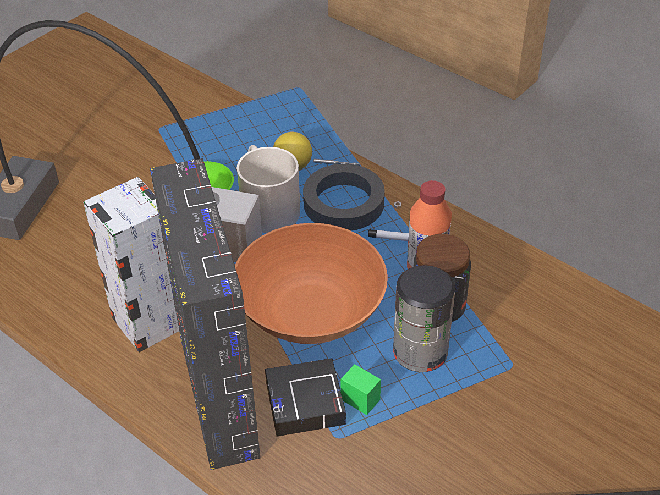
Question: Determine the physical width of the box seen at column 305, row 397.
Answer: about 8 cm

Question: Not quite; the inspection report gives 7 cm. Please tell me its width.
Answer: 7 cm

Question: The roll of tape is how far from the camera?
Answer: about 124.6 cm

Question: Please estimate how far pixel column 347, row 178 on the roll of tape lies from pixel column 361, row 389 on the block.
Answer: about 34 cm

